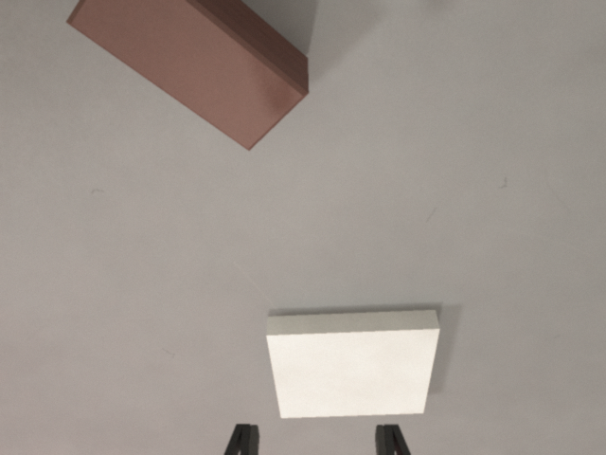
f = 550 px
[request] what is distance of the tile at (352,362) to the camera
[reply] 0.238 meters
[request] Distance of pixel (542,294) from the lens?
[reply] 0.222 meters
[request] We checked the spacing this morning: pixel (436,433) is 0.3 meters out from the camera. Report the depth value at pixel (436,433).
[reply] 0.3 meters
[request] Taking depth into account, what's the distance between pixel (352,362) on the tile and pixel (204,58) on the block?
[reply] 0.151 meters
